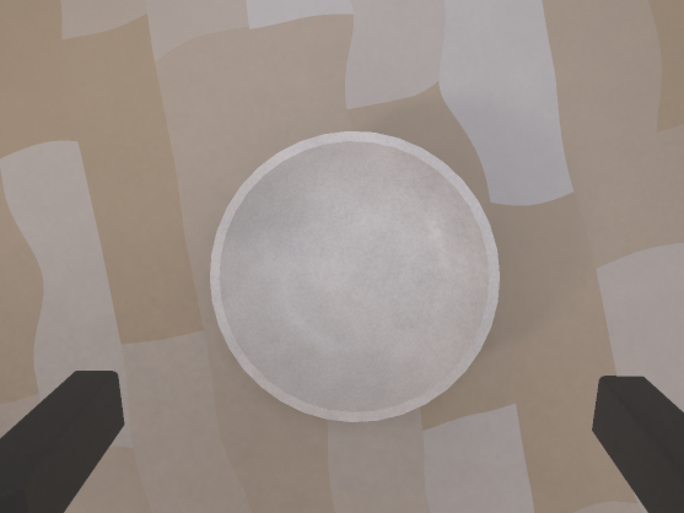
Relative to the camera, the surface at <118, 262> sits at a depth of 0.2m.
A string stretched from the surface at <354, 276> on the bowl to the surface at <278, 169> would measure 0.04m.
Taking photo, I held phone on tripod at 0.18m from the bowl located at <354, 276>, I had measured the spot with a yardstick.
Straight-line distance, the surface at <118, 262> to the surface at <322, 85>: 0.09m.
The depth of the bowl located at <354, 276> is 0.18m.
